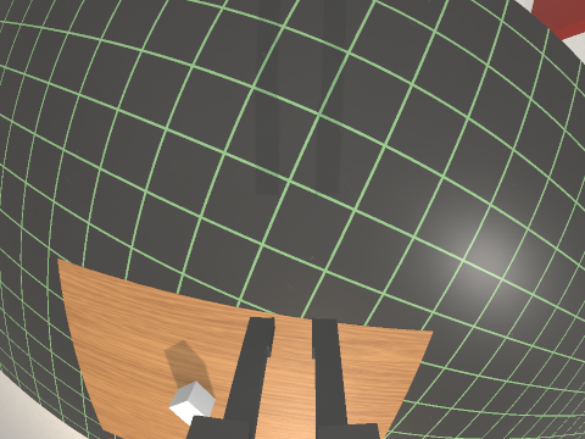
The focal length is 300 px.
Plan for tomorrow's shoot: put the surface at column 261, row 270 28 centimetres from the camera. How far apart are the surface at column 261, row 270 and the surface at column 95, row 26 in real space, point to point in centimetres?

24.1 centimetres

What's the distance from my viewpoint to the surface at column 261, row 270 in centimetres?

20.8 centimetres

